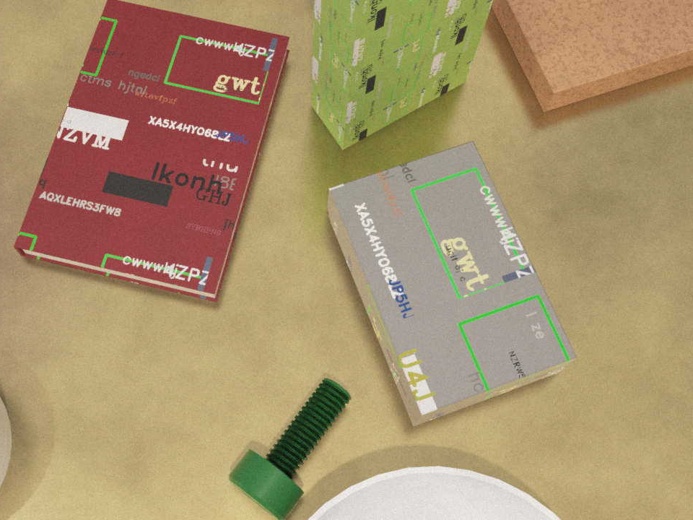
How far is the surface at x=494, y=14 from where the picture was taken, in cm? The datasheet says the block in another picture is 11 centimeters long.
61.2 centimeters
